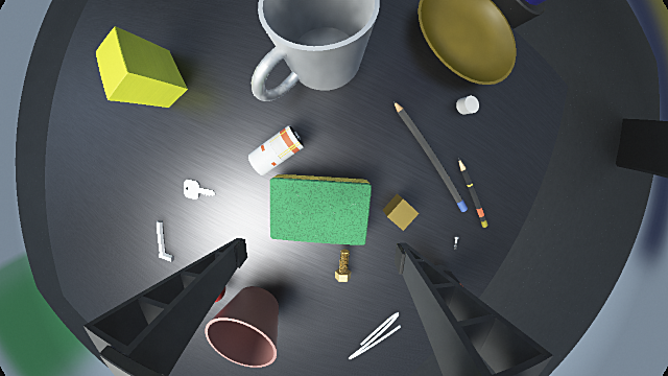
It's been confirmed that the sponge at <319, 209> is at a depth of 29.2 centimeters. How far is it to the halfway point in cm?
14.6
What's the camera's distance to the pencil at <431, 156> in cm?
30.4
